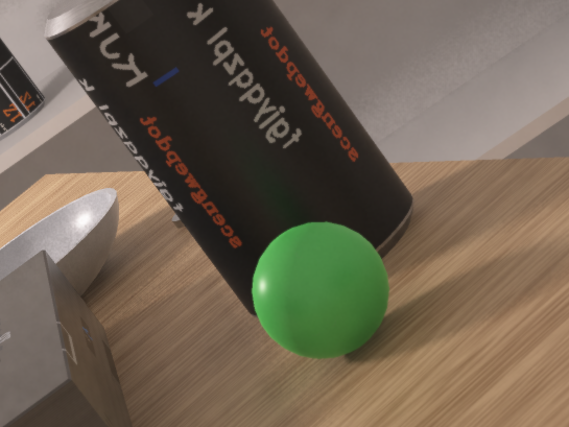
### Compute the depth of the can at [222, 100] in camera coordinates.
70.3 centimeters.

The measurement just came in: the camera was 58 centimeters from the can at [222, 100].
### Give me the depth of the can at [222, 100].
58 centimeters.

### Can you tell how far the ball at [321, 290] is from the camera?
53.1 centimeters.

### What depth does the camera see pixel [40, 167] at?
181.8 centimeters.

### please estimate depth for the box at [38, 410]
55.5 centimeters.

